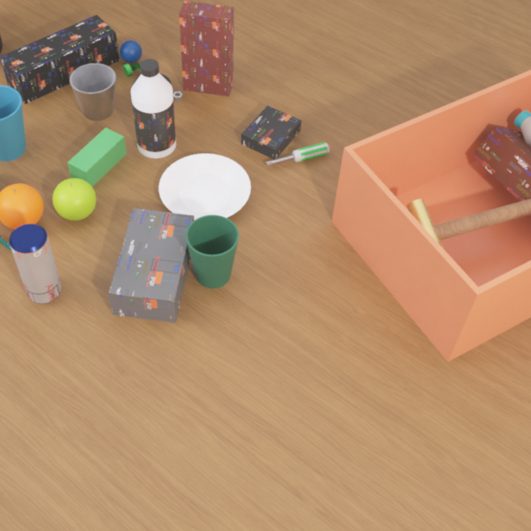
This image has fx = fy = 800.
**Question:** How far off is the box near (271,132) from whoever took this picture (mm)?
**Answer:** about 1402 millimeters

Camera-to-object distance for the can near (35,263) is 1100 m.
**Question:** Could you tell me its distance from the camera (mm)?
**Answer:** It looks closer to 1131 millimeters, so I'd double-check that 1100 m.

